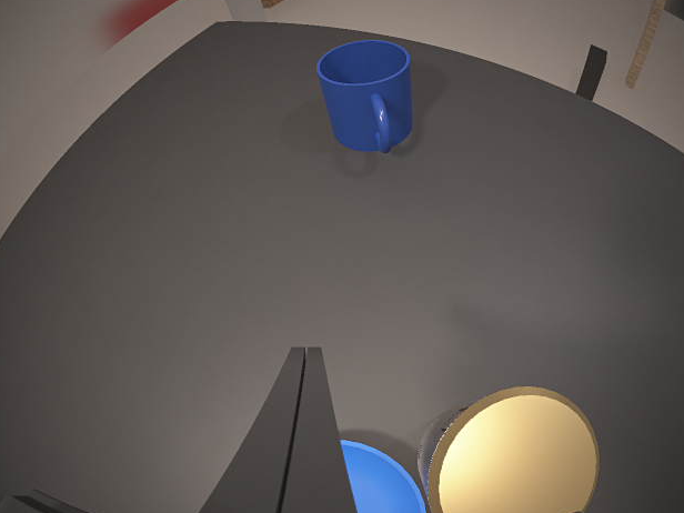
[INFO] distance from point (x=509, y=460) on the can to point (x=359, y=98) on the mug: 27.6 cm
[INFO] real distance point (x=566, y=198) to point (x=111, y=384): 46.2 cm
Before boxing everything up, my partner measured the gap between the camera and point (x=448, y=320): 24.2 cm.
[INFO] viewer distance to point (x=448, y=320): 24.2 cm
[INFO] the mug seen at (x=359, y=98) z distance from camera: 27.4 cm
